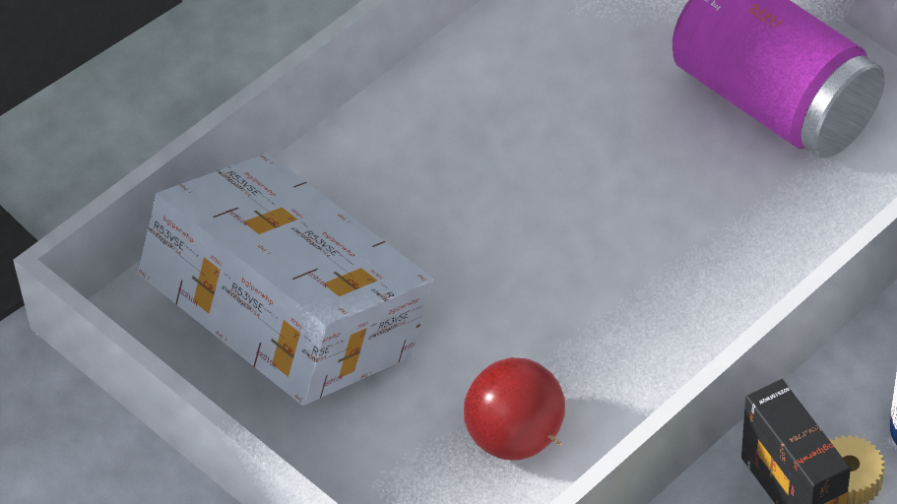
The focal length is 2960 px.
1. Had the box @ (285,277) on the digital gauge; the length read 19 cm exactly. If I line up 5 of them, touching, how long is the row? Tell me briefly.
It works out to 95 cm.
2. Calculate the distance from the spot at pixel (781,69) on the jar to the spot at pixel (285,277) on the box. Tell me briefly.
I get 39 cm.
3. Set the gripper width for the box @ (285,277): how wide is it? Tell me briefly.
12 cm
